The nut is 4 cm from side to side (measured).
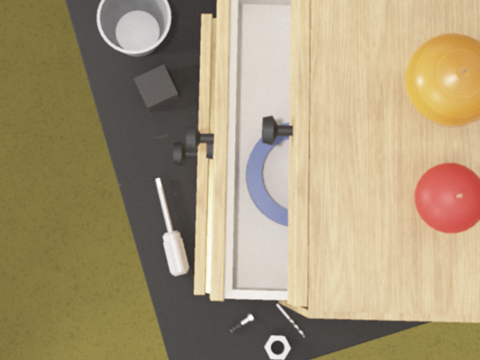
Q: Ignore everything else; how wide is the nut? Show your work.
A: True size = 4.0 cm (your figure)
No estimate is needed, so the answer is 4.0 cm.
